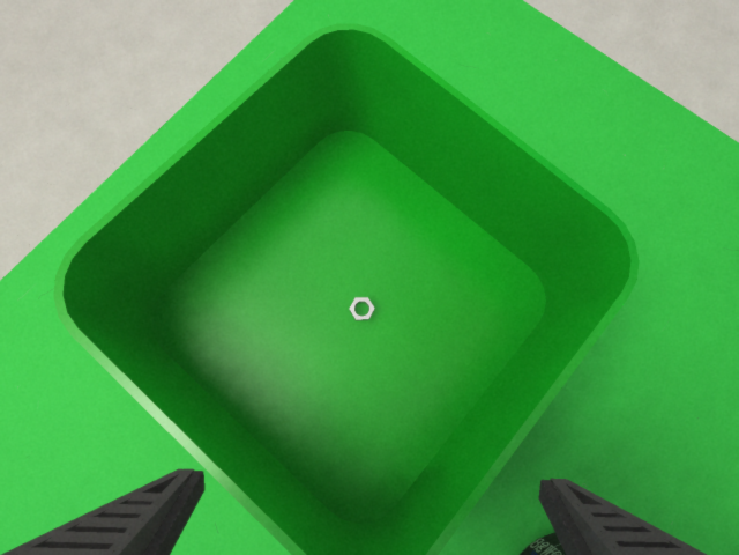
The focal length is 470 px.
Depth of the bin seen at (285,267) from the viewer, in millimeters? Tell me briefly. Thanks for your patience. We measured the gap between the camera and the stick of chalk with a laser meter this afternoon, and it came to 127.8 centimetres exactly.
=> It's 213 mm away.
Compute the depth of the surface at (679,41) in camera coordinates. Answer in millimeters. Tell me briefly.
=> 1064 mm from the camera.
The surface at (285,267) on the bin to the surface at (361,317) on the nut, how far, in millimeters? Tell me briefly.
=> I'd say 42 mm.
